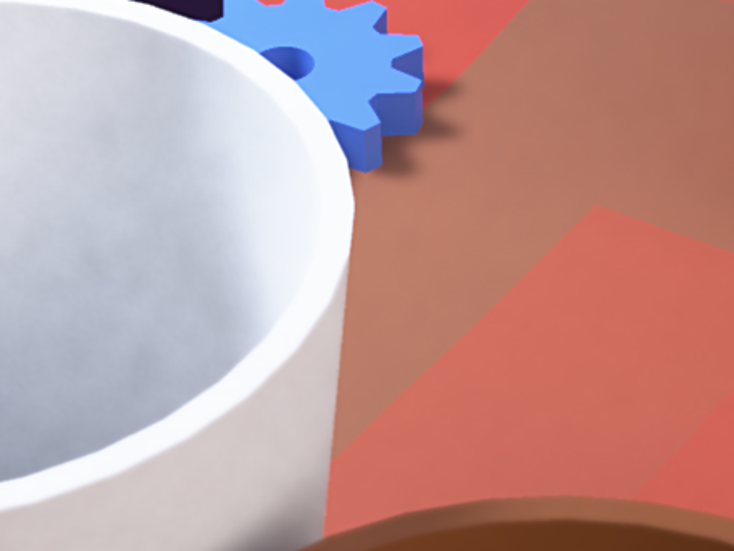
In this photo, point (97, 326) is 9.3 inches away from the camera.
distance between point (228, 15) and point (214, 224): 5.3 inches
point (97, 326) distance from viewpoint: 9.3 inches
